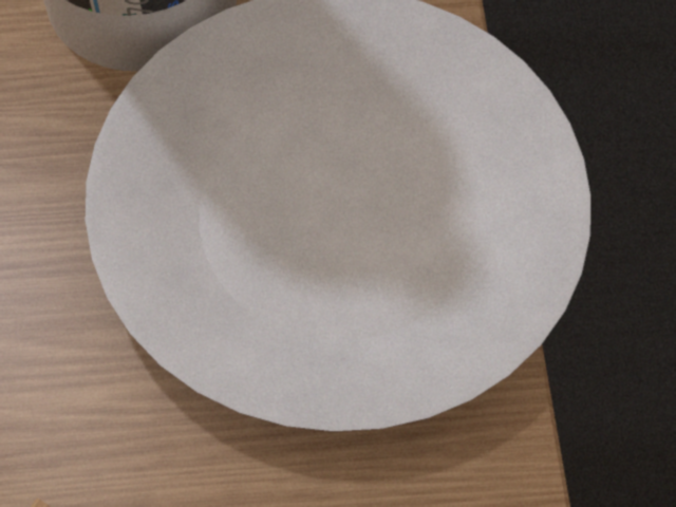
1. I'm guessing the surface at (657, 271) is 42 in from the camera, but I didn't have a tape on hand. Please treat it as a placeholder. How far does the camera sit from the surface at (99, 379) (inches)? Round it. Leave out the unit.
19
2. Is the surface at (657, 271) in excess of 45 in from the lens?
Yes
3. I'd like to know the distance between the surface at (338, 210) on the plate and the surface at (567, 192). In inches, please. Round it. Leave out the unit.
4
